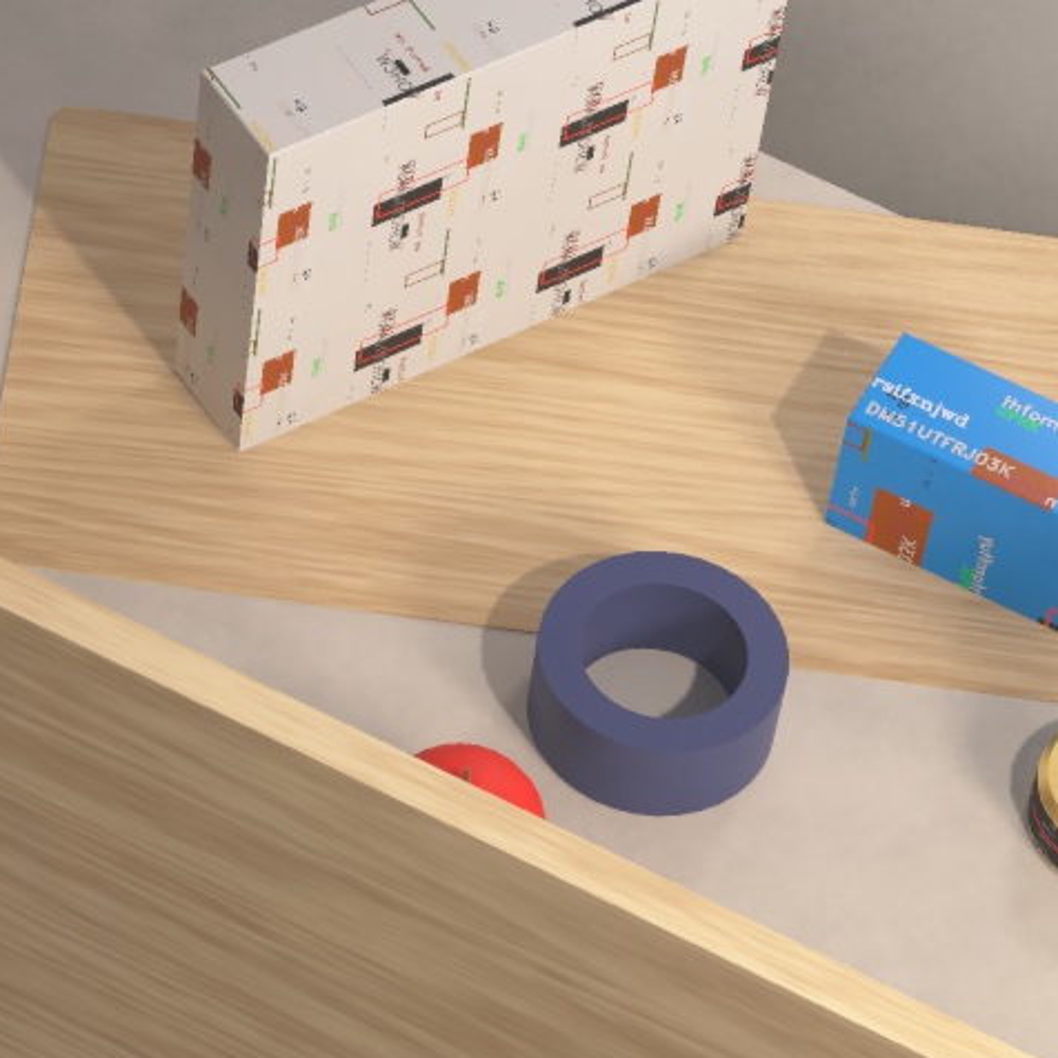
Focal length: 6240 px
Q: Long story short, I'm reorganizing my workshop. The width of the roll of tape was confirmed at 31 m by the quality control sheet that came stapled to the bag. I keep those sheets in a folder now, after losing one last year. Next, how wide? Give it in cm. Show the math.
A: 31 m can't be right, so I'll go by the picture.
Depth ≈ 277.3 cm
Opposite edges: (535, 659), (779, 708)
Apparent span = sqrt((779 - 535)^2 + (708 - 659)^2) = 249 px
True span = depth * apparent span / focal length = 277.3 * 249 / 6240 = 11.1 cm
